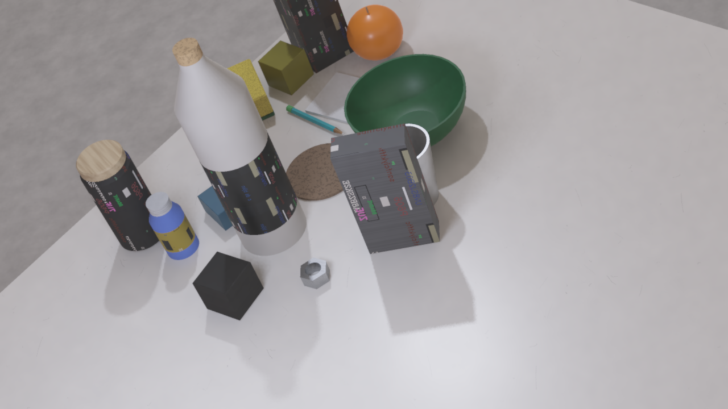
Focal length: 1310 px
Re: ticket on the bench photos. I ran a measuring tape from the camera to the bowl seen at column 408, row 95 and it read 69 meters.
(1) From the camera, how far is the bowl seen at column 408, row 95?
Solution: I think there's been a mix-up: it looks like 1.75 meters, not 69 meters.
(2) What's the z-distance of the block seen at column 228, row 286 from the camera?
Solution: 1.55 meters
